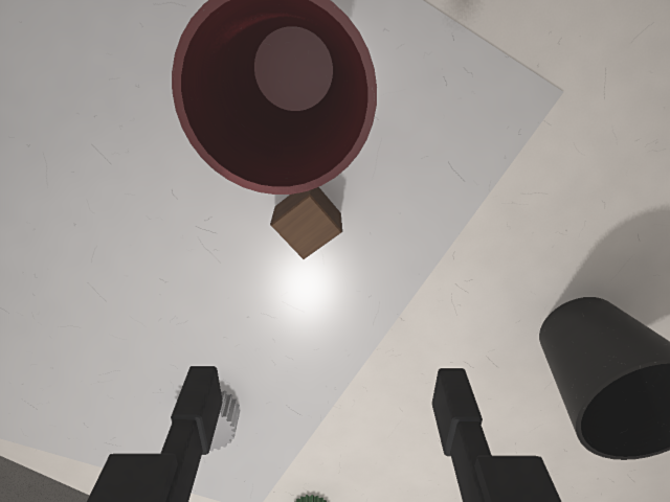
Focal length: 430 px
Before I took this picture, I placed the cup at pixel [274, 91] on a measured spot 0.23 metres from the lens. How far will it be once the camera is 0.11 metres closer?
Going by the figure you gave, it's 0.12 metres.
